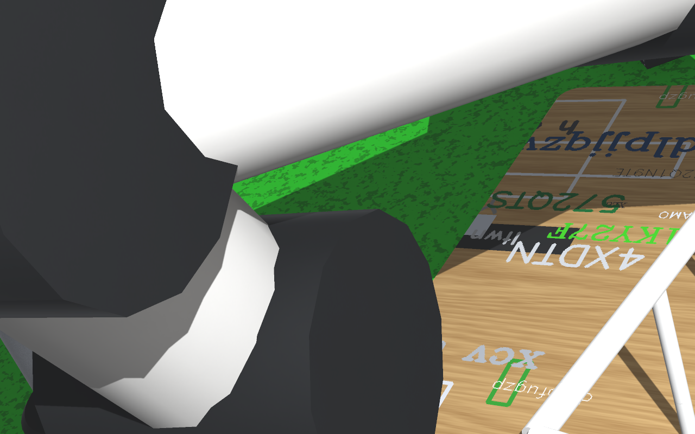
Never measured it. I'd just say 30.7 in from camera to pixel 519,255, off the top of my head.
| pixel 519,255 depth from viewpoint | 27.5 in |
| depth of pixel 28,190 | 10.2 in |
